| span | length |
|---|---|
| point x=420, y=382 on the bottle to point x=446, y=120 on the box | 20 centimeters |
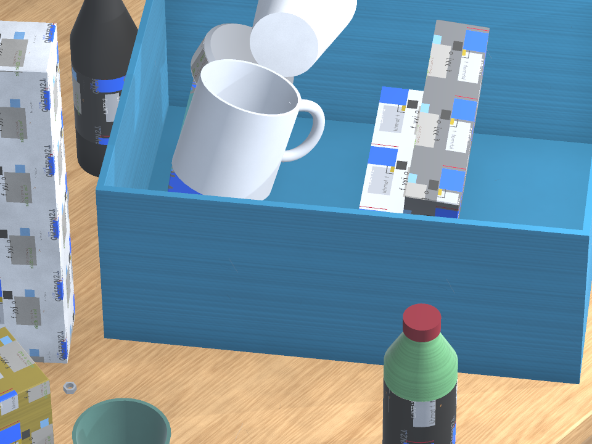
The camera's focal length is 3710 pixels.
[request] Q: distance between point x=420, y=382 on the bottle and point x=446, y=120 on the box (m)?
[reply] 0.2
